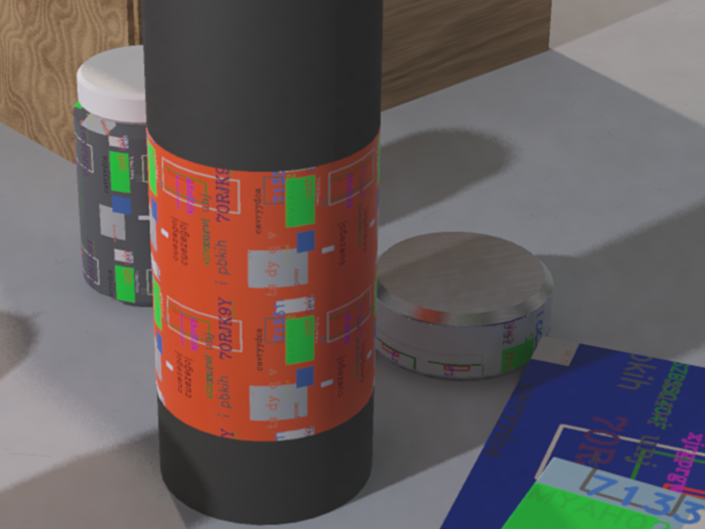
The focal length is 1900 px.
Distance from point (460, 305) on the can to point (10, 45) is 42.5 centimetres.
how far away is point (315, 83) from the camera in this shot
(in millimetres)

818 mm.

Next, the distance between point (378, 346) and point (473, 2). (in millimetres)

409 mm

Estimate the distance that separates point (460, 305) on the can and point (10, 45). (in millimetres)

It comes to 425 mm.

